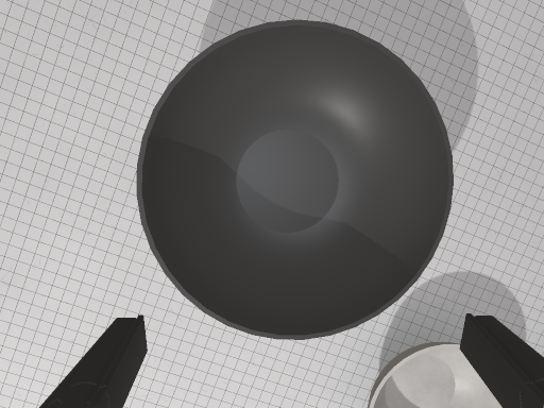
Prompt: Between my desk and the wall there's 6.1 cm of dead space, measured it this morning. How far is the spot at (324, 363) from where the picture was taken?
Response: approx. 30.2 cm

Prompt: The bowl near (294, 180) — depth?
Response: approx. 27.8 cm

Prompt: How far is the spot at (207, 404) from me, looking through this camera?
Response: approx. 29.8 cm

